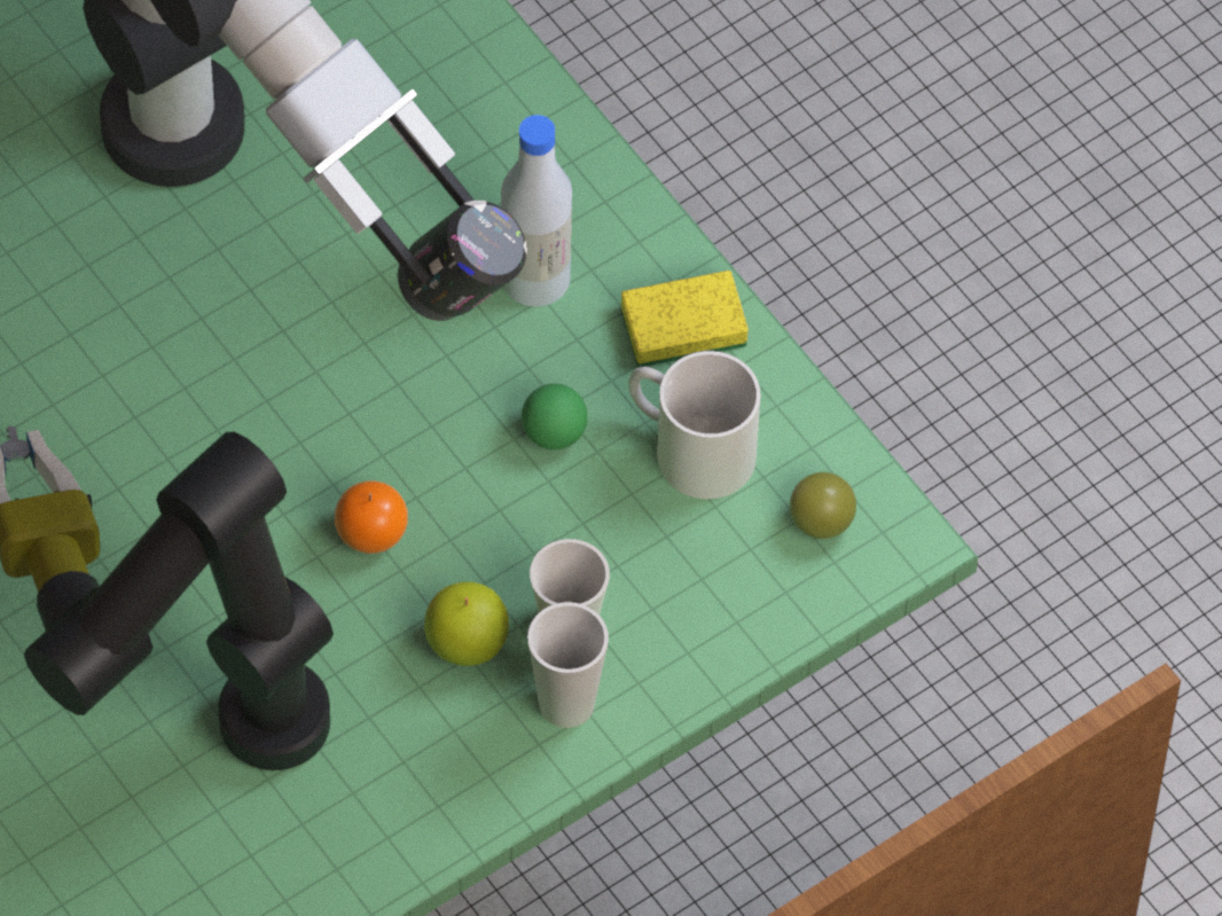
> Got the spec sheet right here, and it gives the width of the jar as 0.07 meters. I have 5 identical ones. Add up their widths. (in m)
0.35 meters
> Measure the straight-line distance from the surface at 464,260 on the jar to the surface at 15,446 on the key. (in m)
0.47 meters
